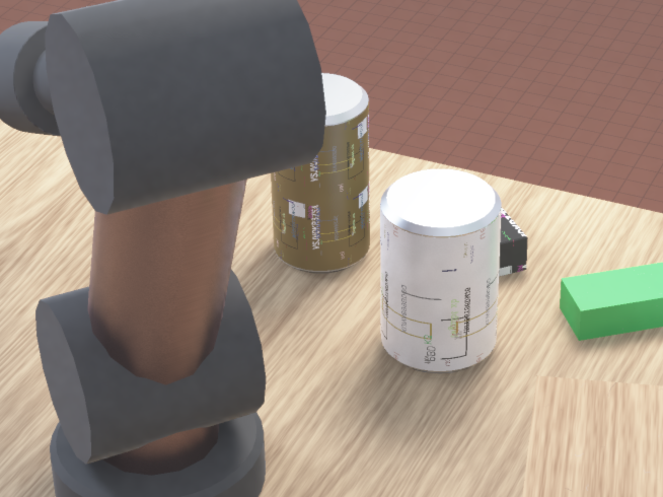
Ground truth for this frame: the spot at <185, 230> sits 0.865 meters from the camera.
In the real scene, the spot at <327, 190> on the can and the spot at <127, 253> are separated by 0.32 meters, point to point.
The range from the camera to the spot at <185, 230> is 0.865 meters.
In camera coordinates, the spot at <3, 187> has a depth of 1.326 meters.
